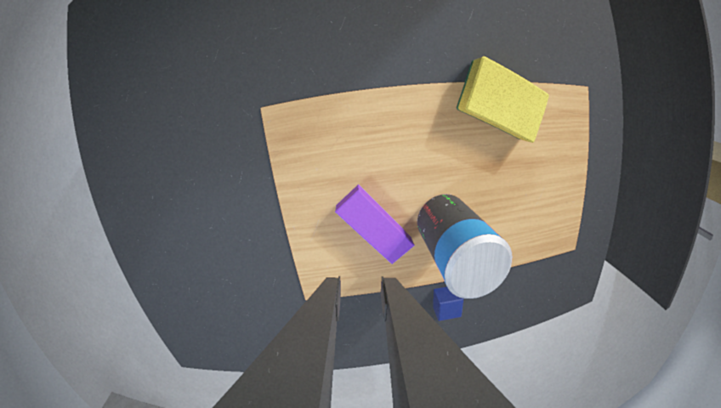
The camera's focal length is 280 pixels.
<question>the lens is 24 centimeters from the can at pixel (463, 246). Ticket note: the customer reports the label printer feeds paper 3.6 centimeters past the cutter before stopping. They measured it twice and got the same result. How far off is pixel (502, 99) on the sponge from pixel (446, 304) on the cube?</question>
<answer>29.2 centimeters</answer>
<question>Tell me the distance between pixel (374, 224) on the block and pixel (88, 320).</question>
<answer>256.5 centimeters</answer>
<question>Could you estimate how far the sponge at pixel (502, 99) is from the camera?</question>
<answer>28.9 centimeters</answer>
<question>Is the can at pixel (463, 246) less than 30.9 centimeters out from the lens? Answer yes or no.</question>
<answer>yes</answer>
